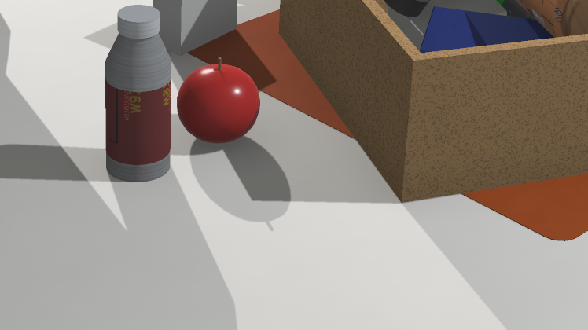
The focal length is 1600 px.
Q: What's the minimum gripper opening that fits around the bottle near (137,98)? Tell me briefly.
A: Maybe 1.8 inches.
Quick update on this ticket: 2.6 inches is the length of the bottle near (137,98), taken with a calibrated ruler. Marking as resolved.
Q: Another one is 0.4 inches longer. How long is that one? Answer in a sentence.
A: That comes to 3 inches.
